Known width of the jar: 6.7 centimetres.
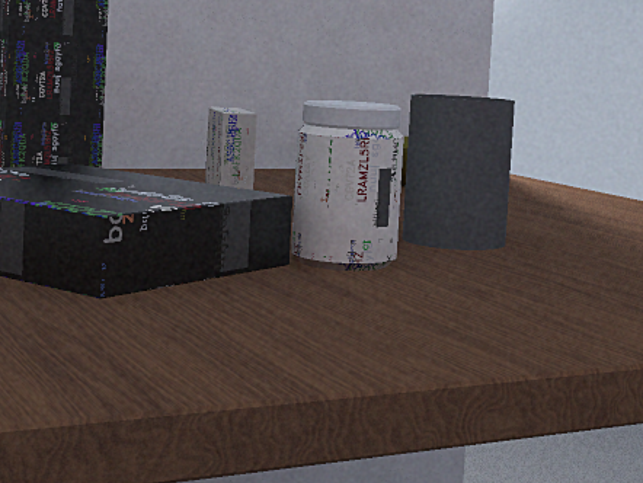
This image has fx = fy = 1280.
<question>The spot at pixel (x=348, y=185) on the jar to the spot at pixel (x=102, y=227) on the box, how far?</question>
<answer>17.8 centimetres</answer>
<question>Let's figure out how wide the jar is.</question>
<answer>6.7 centimetres</answer>
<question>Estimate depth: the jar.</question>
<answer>81.4 centimetres</answer>
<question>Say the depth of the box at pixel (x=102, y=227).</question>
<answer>69.2 centimetres</answer>
